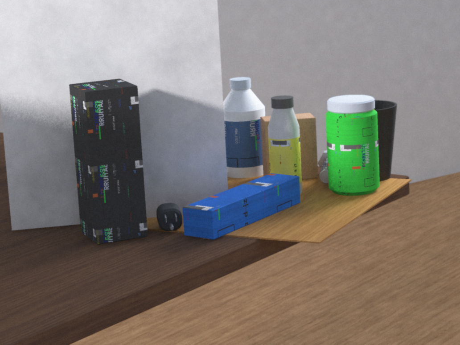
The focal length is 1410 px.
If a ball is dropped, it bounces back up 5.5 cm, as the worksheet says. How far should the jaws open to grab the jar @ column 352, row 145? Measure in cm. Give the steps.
Distance ≈ 188.1 cm
Opposite edges: (327, 146), (378, 144)
Size in the image = √((378 - 327)² + (146 - 144)²) = 51 px
Actual size = distance · size in the image / focal length = 188.1 · 51 / 1410 = 6.8 cm
